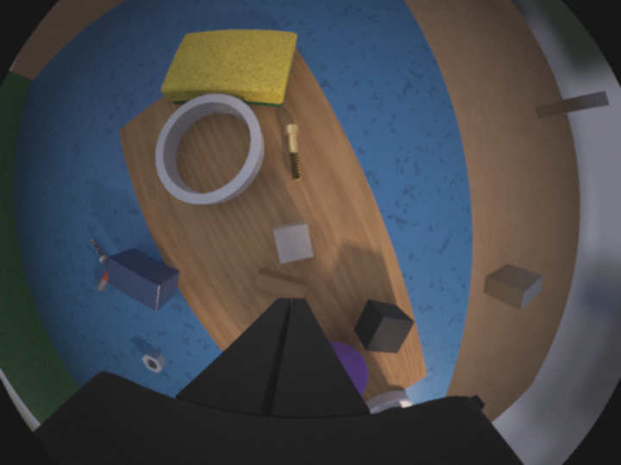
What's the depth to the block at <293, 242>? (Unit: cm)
15.7 centimetres, roughly.
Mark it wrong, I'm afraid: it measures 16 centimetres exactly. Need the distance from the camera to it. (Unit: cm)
It's 16 centimetres away.
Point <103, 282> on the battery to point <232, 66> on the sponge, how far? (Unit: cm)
I get 26.1 centimetres.
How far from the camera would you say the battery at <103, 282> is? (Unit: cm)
That's 15.6 centimetres.
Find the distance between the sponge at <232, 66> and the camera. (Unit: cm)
The camera is 12.9 centimetres from the sponge at <232, 66>.
